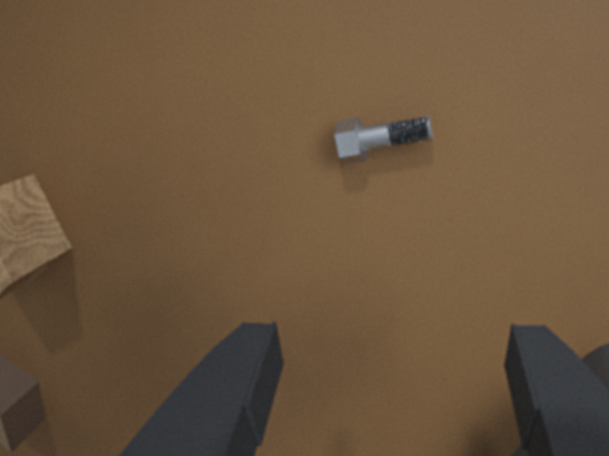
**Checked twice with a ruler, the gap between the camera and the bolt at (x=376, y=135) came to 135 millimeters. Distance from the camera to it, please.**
135 millimeters

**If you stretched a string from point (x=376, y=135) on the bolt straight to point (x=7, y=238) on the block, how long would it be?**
158 millimeters

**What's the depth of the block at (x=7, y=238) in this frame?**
179 millimeters

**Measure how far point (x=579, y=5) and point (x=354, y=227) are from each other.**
100 millimeters

